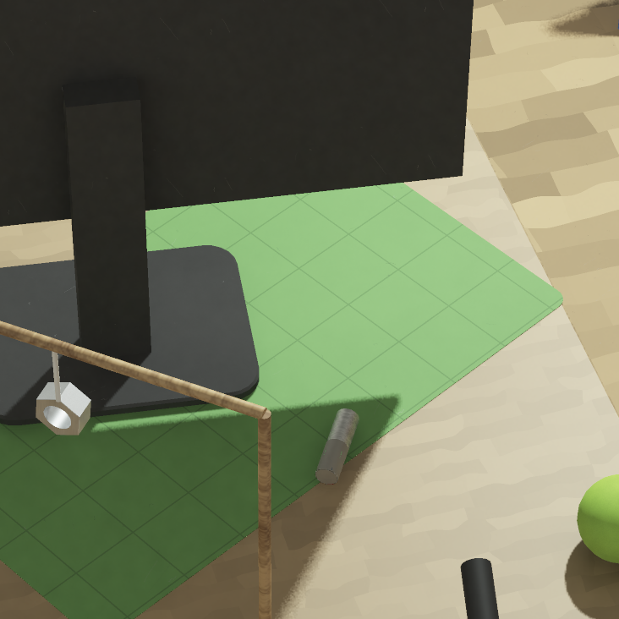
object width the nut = 4 cm
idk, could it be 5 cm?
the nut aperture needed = 4 cm
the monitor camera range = 224 cm
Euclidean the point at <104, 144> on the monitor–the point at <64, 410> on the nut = 32 cm
